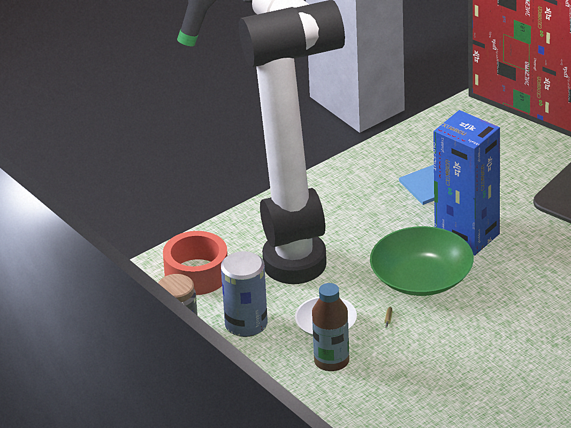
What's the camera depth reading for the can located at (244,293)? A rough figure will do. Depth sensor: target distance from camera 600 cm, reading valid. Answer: 600 cm.
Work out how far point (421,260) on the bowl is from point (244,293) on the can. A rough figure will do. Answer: 42 cm.
